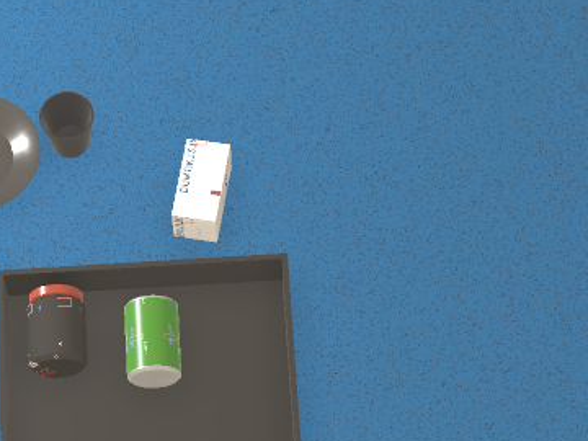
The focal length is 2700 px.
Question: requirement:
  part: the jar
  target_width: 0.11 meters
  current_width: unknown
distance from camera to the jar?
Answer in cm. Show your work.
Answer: Actual span: about 7.8 cm
Endpoints: (28, 330), (85, 330)
Span in pixels = 85 - 28 = 57 px
Depth = focal length * actual span / span in pixels = 2700 * 7.8 / 57 = 369.5 cm
